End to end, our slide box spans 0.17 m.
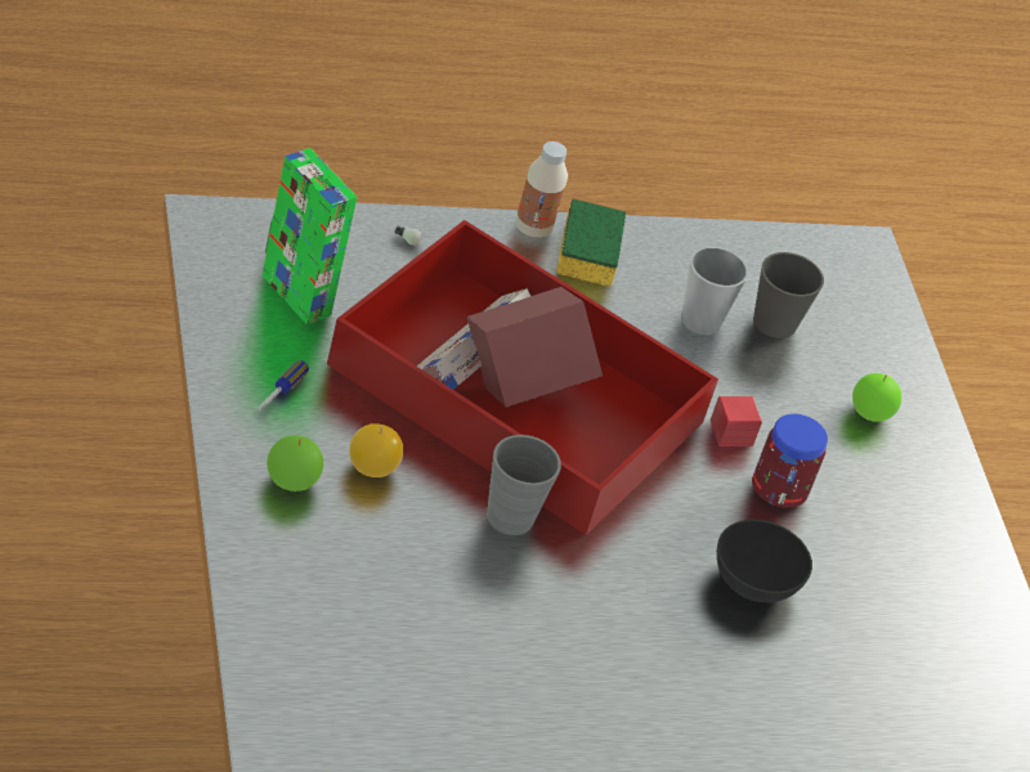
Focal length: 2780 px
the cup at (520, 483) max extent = 0.1 m
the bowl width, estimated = 0.1 m
